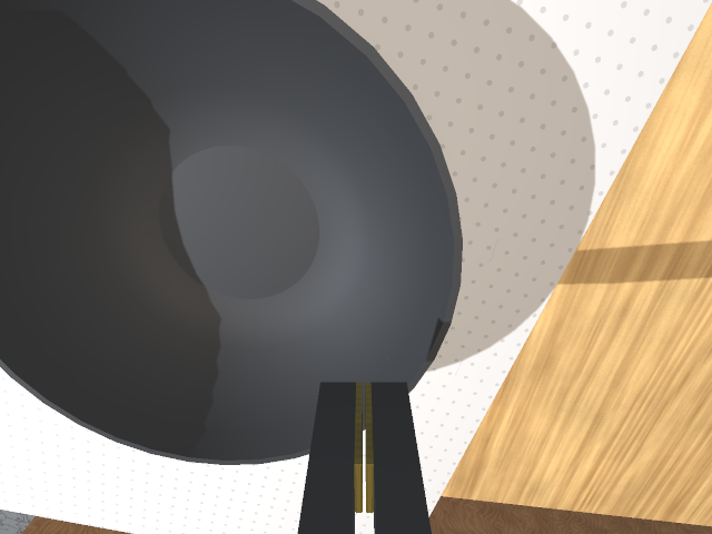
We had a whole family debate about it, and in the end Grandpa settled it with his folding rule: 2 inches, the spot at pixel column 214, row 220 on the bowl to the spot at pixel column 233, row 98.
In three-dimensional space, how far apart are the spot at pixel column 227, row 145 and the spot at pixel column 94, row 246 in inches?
3
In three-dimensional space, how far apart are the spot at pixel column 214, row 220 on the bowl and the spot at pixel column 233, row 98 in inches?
2
